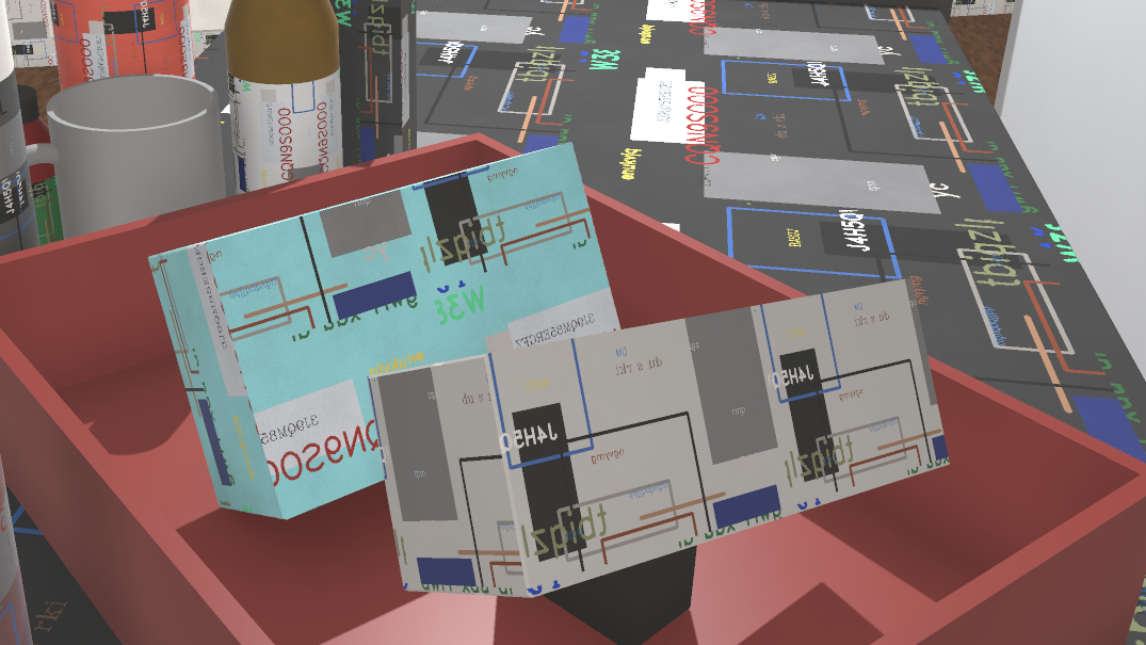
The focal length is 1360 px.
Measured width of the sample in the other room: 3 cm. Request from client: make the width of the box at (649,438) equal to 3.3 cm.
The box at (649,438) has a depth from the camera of 40.8 cm.
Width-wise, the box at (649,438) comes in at 6.7 cm.
